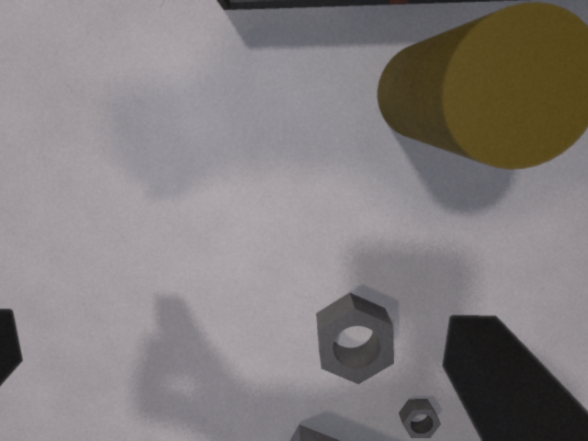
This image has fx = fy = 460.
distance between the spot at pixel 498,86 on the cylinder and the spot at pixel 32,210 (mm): 150
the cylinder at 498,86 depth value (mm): 88
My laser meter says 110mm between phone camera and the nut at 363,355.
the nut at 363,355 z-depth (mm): 110
